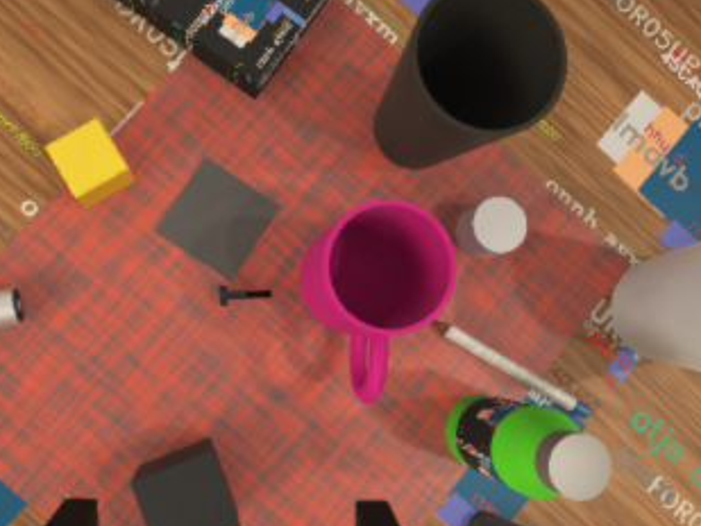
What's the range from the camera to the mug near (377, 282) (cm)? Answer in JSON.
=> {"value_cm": 40.2}
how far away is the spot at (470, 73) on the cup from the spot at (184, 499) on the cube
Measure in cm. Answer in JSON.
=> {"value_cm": 28}
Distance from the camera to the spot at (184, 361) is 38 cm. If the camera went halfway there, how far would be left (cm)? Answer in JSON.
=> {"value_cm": 19}
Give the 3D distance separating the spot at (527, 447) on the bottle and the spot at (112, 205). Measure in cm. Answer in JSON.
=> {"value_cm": 26.3}
